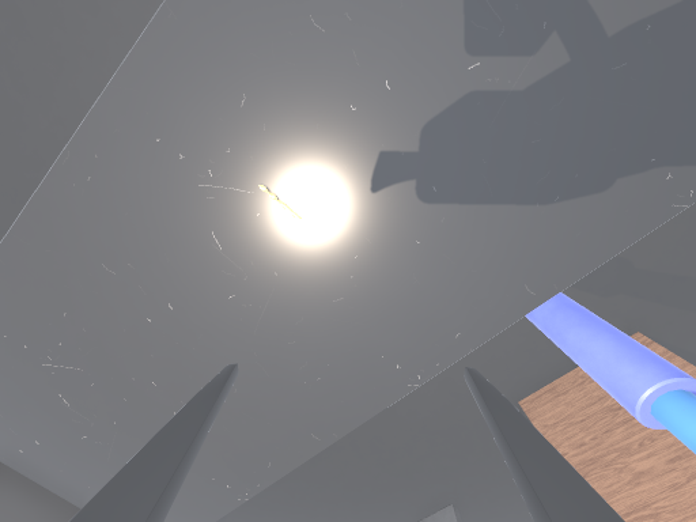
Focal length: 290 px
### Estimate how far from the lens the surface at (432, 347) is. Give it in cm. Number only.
39.6

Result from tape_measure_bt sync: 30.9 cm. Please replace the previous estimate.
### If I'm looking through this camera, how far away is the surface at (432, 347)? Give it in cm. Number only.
30.9

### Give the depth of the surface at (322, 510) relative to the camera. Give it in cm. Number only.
140.5

